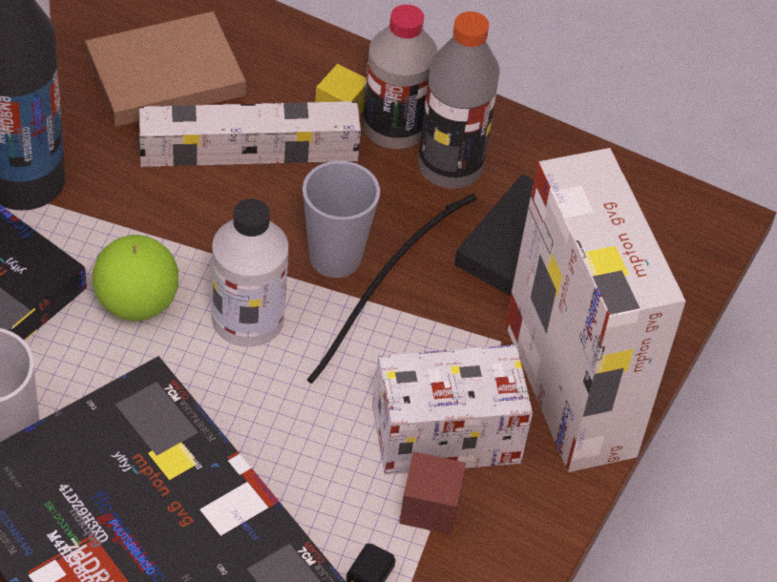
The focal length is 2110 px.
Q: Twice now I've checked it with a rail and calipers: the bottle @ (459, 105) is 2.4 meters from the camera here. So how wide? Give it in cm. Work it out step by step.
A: Distance from the camera ≈ 240.0 cm (from the question)
Edges: (427, 94), (494, 105)
Span in pixels = √((494 − 427)² + (105 − 94)²) = 68 px
Physical span = distance from the camera × span in pixels ÷ focal length = 240.0 × 68 ÷ 2110 = 7.7 cm
